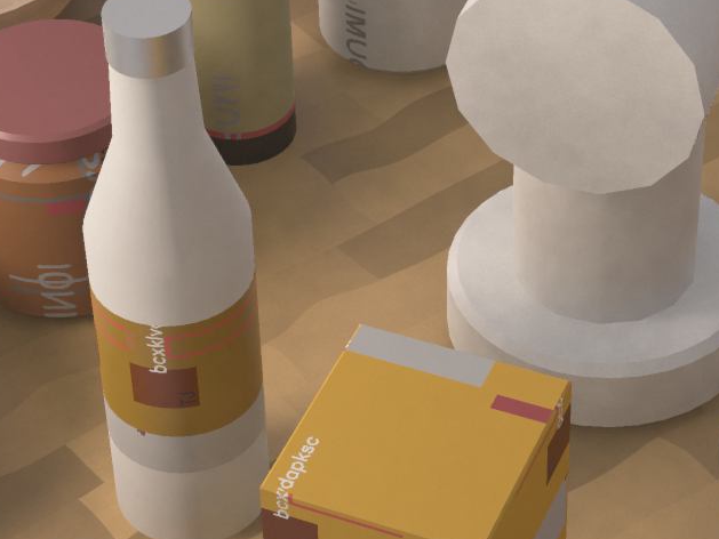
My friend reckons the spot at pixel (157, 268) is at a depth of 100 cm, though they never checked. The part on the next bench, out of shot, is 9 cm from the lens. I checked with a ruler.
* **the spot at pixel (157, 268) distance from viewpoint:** 92 cm
